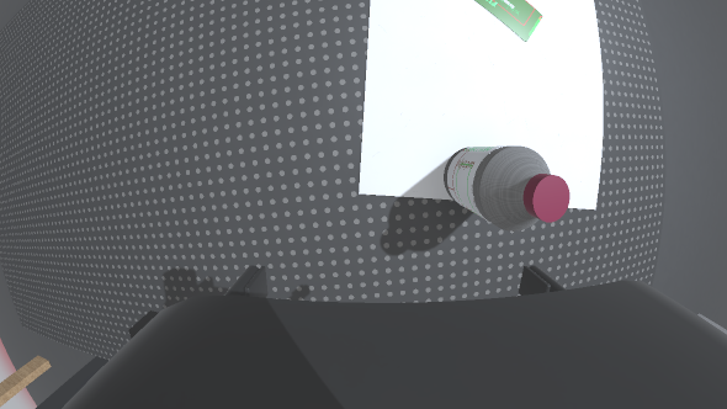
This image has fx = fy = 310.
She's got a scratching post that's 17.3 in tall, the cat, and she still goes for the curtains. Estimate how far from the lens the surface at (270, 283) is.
~13.7 in.
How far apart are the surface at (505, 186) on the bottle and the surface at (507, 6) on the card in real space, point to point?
~9.9 in.
